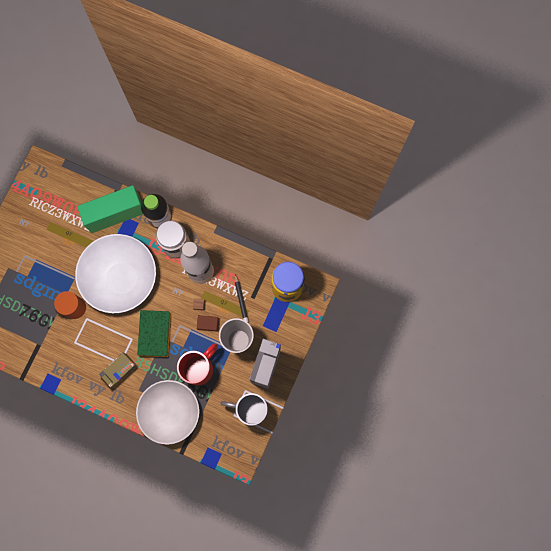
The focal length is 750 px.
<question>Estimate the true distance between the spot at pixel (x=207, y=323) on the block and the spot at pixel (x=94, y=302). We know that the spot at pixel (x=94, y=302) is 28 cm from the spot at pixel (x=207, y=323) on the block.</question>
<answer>28 cm.</answer>
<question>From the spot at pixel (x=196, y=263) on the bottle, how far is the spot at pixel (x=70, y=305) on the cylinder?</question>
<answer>34 cm.</answer>
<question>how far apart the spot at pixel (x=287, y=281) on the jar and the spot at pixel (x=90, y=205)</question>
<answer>53 cm.</answer>
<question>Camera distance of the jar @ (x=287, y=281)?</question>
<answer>173 cm.</answer>
